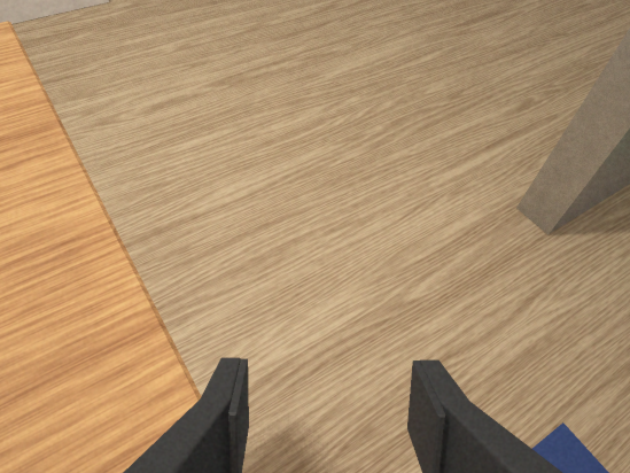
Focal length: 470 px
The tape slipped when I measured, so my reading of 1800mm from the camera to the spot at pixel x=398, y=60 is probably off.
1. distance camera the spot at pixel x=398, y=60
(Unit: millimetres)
approx. 1669mm
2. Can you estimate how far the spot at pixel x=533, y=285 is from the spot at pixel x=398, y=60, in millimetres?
approx. 944mm
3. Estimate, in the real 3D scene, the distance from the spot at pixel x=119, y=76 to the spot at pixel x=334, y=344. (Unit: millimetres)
approx. 1129mm
